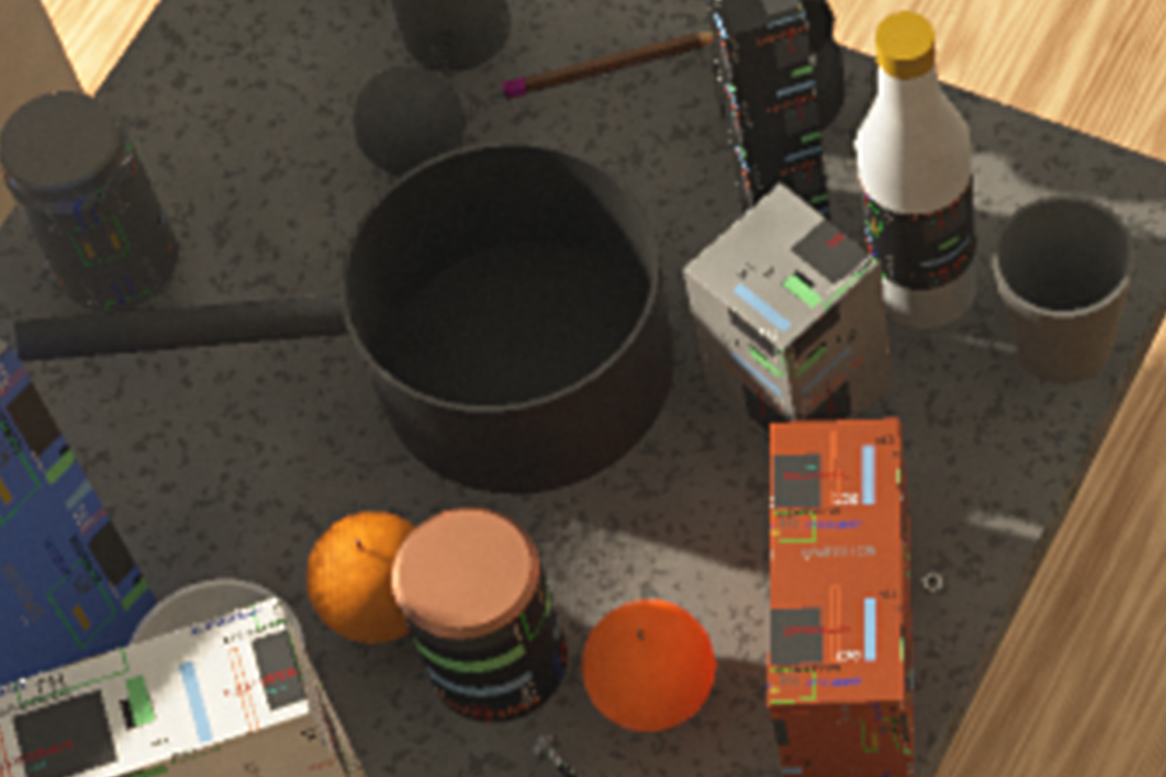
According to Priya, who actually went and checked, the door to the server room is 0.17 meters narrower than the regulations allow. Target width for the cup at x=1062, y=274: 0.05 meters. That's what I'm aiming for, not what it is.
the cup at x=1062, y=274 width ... 0.07 meters.
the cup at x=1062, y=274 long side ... 0.1 meters.
